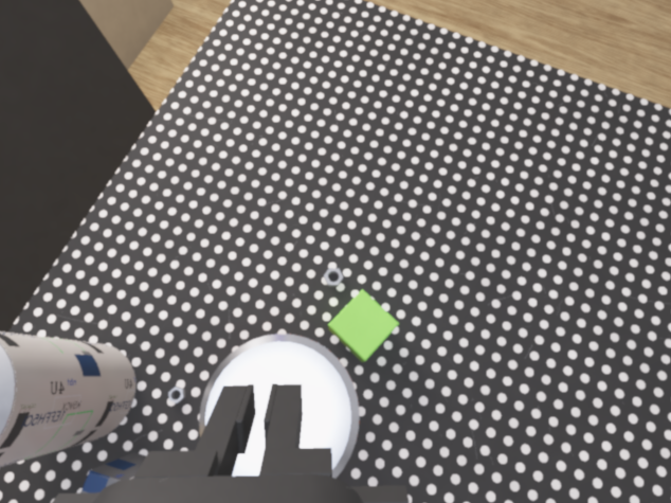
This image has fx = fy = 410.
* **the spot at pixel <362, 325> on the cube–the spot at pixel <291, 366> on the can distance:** 9 centimeters
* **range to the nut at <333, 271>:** 31 centimeters
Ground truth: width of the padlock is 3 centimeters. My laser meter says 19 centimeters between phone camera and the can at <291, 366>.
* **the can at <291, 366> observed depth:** 19 centimeters
